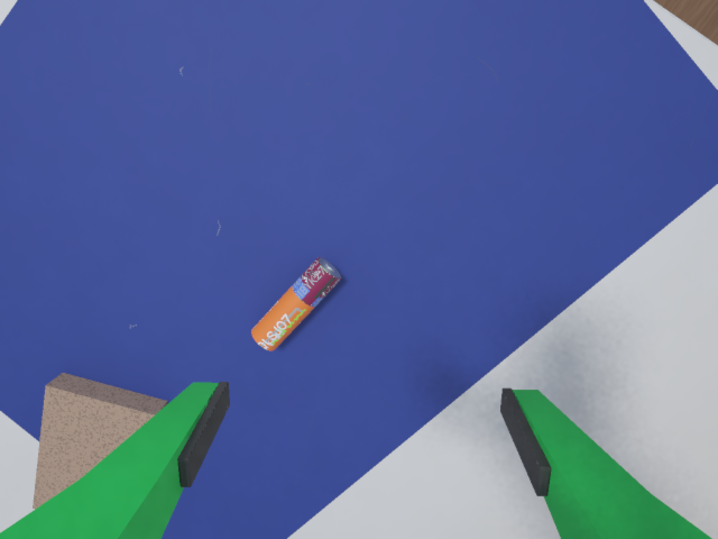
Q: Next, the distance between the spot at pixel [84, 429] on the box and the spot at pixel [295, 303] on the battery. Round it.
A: It comes to 0.18 metres.
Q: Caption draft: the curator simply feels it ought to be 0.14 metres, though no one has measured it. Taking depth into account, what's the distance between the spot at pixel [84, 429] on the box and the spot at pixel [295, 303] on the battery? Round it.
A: I'd say 0.18 metres.
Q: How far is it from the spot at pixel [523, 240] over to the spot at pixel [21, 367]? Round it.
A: Around 0.37 metres, point to point.
